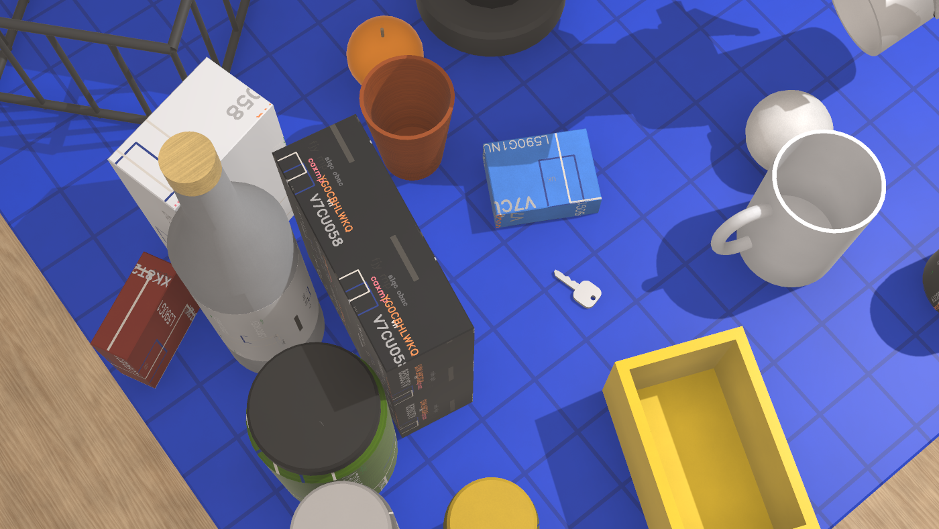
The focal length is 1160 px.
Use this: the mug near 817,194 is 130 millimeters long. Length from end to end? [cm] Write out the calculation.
True span = 13.0 cm (your figure)
Answer: 13.0 cm
